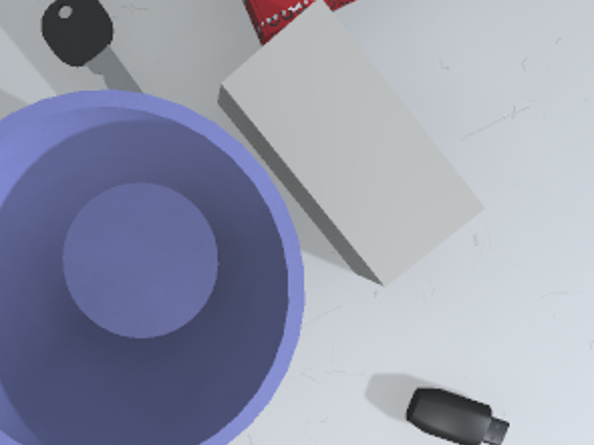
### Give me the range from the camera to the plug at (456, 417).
Measured from the camera, the plug at (456, 417) is 21.4 centimetres away.

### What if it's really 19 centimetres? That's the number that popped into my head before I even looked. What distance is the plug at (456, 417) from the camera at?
The scene depth at the plug at (456, 417) is 21.4 centimetres.

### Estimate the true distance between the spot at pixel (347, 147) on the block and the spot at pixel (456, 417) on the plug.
The vector from the spot at pixel (347, 147) on the block to the spot at pixel (456, 417) on the plug has a length of 9 centimetres.

